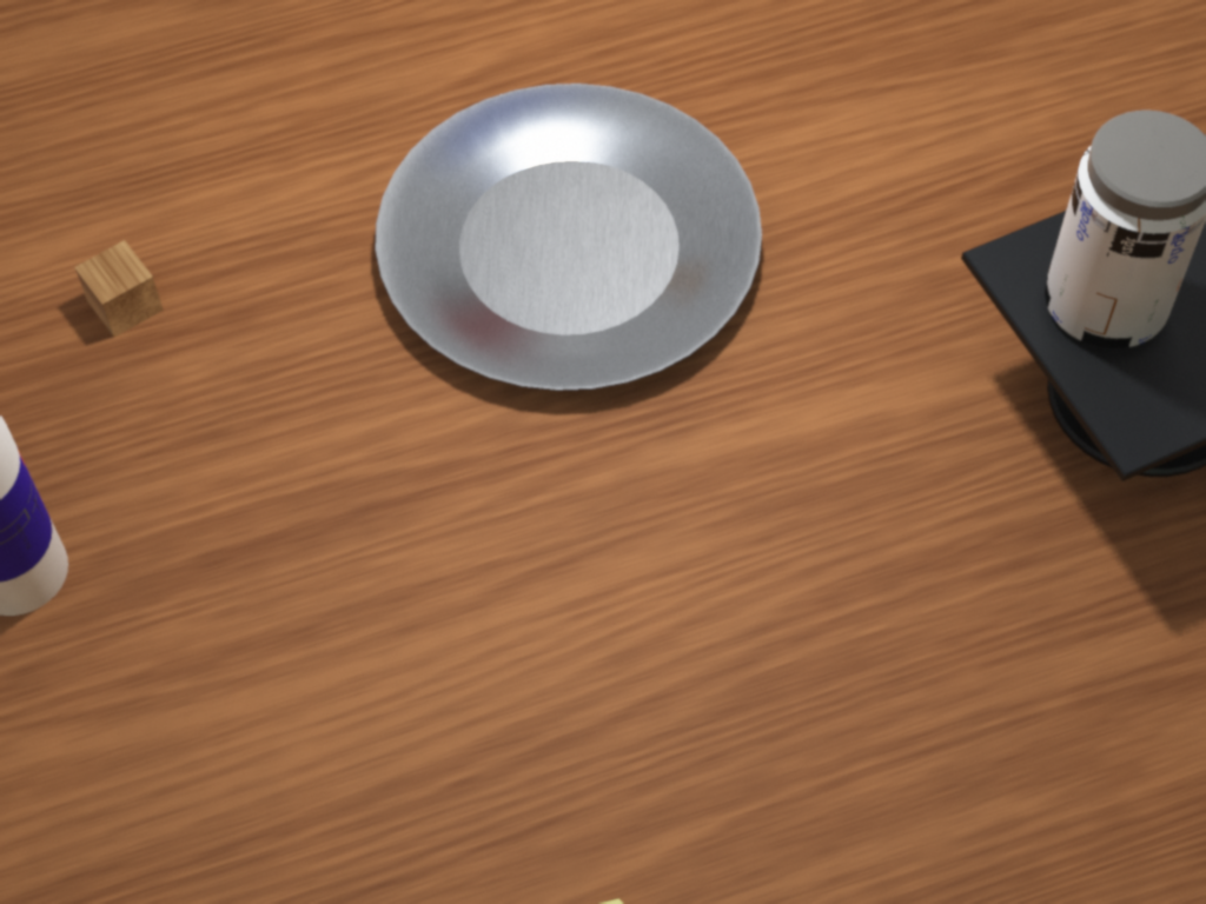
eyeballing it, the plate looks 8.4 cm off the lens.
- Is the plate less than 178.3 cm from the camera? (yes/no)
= Yes
